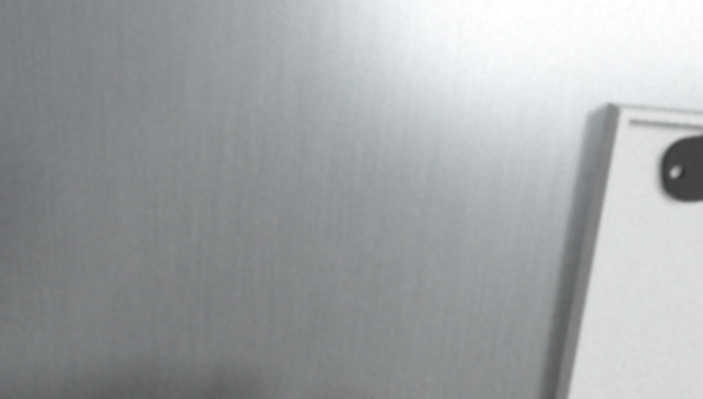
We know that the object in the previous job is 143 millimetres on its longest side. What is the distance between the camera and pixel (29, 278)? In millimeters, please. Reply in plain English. 235 millimetres from the camera.
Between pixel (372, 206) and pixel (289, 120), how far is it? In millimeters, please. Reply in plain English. 37 millimetres or so.
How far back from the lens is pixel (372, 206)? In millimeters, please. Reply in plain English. It's roughly 223 millimetres from the lens.
